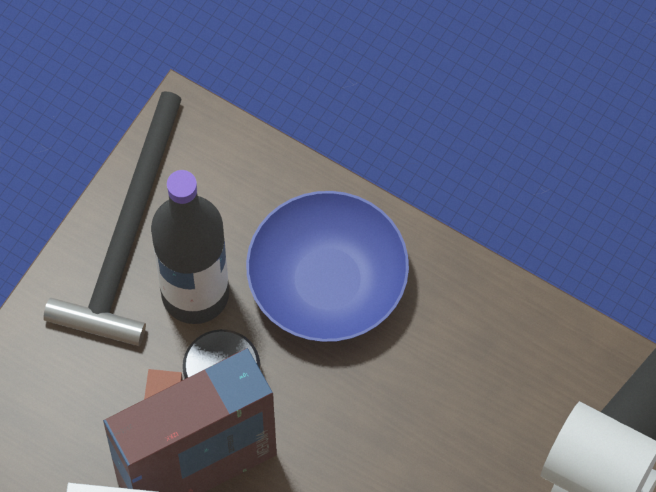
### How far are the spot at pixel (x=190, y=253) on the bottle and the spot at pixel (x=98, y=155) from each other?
4.2 feet.

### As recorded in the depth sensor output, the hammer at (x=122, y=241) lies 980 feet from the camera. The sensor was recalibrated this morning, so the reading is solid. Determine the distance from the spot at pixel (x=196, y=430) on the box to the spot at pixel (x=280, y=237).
1.2 feet.

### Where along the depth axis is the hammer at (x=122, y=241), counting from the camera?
About 10.4 feet, going by the photo. Is 980 feet a typo?

